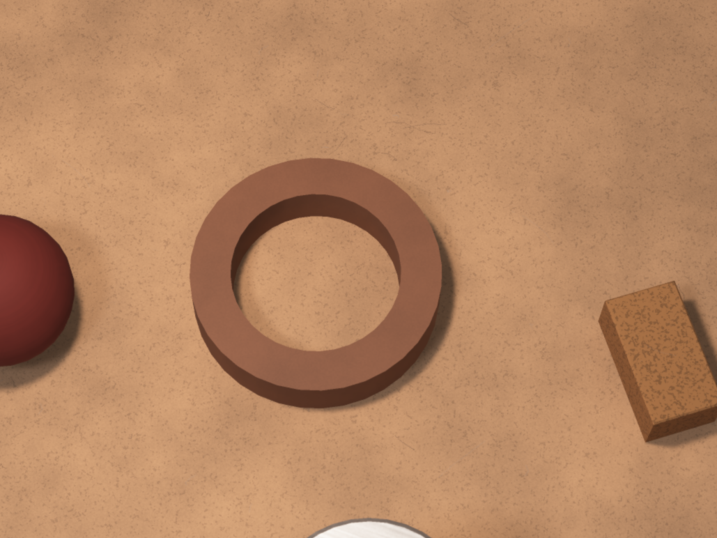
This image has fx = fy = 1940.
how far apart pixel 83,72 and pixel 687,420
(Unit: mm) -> I'd say 329mm.
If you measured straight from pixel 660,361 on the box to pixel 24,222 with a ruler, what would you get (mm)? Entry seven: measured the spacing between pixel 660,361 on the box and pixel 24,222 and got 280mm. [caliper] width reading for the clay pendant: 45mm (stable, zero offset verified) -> It's 280mm, as stated.
